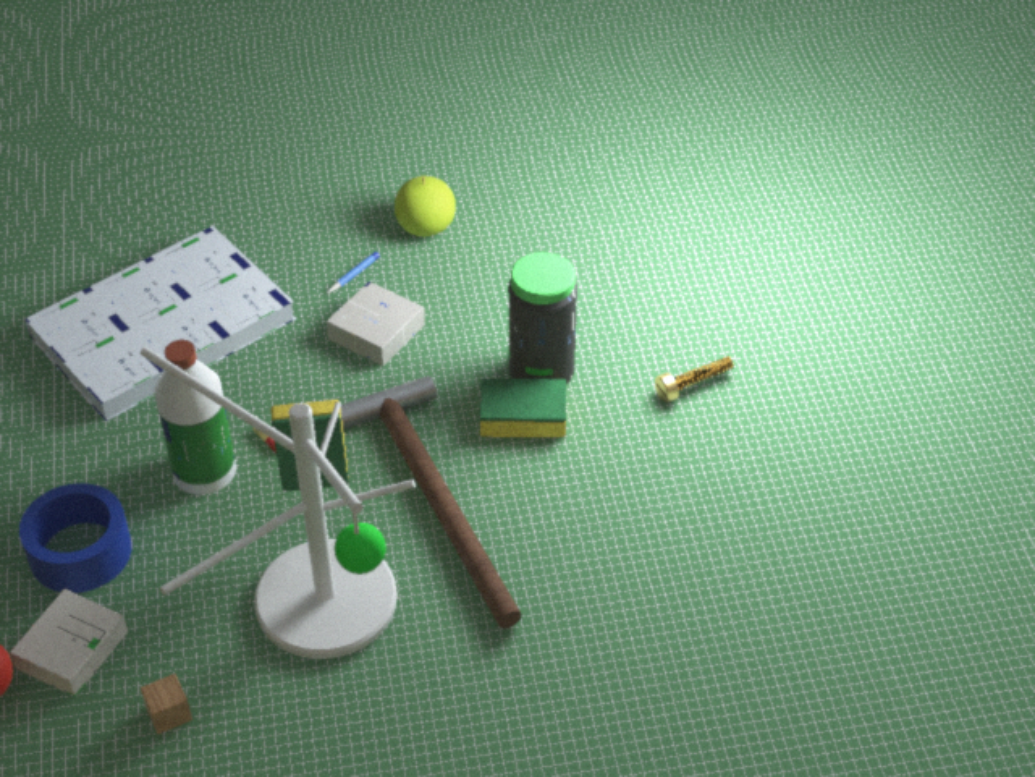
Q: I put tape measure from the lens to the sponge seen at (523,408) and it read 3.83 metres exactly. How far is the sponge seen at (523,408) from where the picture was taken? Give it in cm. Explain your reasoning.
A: Depth = 383.0 cm (your figure)
No estimate is needed, so the answer is 383.0 cm.
